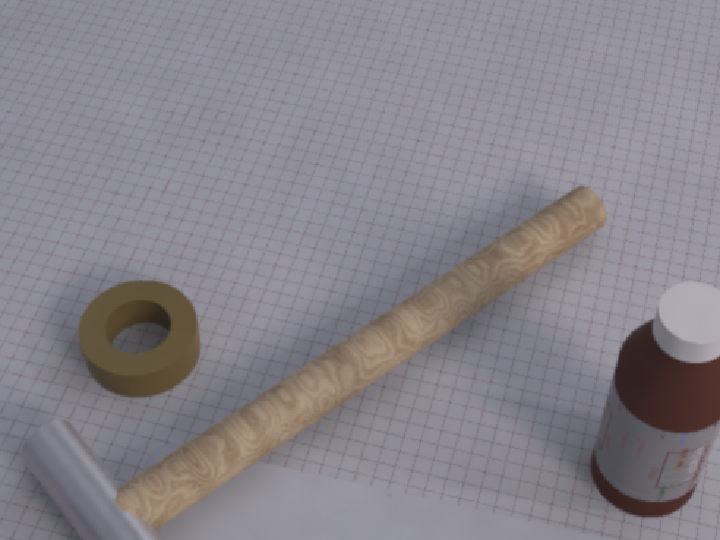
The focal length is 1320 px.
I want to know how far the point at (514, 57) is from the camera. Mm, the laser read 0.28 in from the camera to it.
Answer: It looks closer to 30.8 in, so I'd double-check that 0.28 in.
